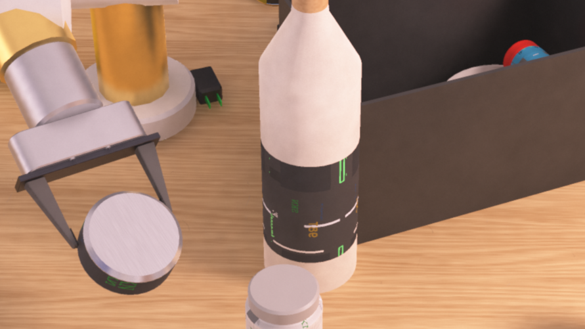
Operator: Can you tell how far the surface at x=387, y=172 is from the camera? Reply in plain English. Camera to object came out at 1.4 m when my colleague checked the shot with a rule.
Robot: The camera is separated from the surface at x=387, y=172 by 1.4 m.
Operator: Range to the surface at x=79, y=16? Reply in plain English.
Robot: Seen from the camera, the surface at x=79, y=16 lies at a depth of 1.75 m.
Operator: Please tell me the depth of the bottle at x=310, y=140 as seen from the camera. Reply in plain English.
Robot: Seen from the camera, the bottle at x=310, y=140 lies at a depth of 1.27 m.
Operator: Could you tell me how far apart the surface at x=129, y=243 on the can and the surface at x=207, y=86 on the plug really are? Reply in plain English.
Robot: Measured in 3D, the distance from the surface at x=129, y=243 on the can to the surface at x=207, y=86 on the plug is 0.39 m.
